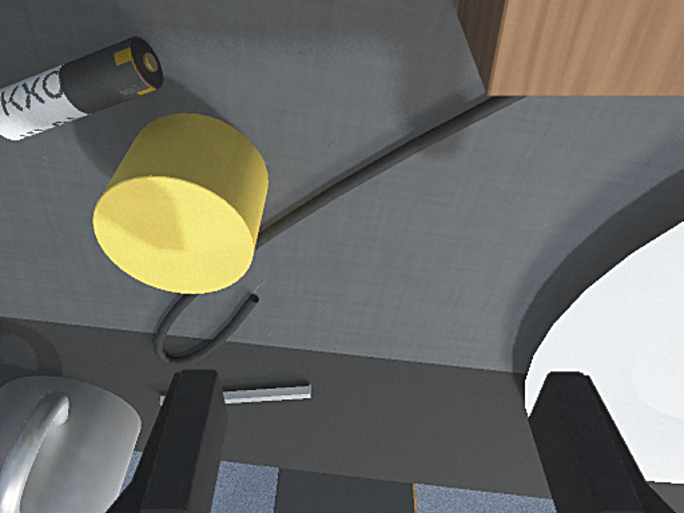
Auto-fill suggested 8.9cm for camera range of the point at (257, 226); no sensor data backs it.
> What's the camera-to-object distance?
15.6cm
